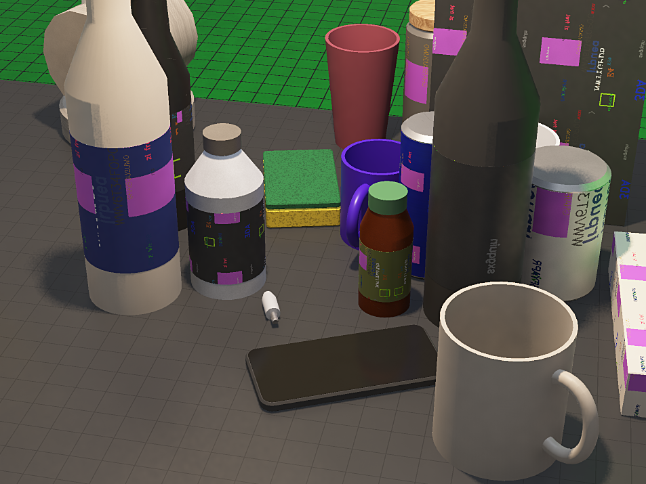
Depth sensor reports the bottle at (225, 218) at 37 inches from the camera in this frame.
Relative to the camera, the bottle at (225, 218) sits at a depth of 37 inches.
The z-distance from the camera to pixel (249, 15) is 138.7 inches.
